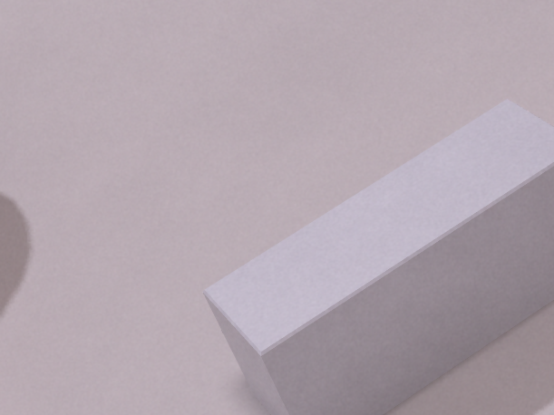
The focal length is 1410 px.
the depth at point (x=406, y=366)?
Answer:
About 257 mm
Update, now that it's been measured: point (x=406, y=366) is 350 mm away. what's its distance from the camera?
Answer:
350 mm
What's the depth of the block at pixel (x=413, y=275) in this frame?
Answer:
About 338 mm
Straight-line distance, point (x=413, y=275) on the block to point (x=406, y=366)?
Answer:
About 26 mm
